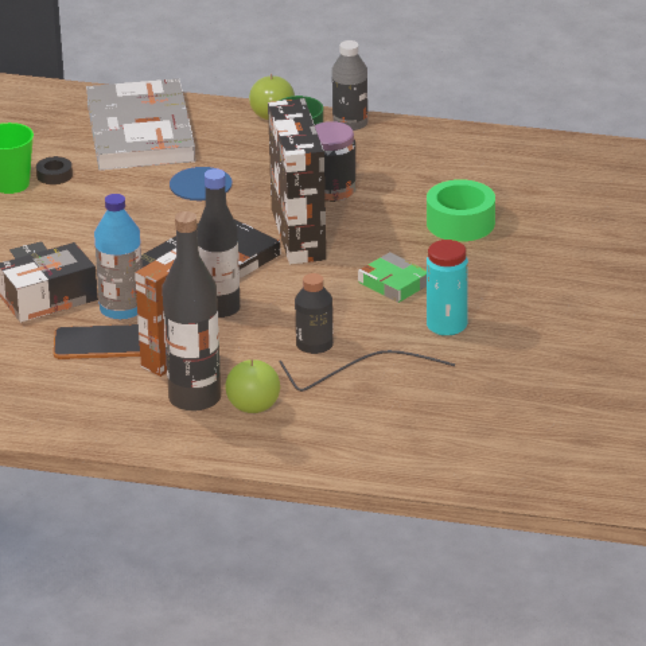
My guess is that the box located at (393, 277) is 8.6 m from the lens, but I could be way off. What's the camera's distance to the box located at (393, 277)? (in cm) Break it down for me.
Physical size: about 8.9 cm
Edges: (369, 265), (419, 290)
Size in pixels = sqrt((419 - 369)^2 + (290 - 265)^2) = 56 px
Focal length: about 3030 px
Depth = focal length * physical size / size in pixels = 3030 * 8.9 / 56 = 481.6 cm
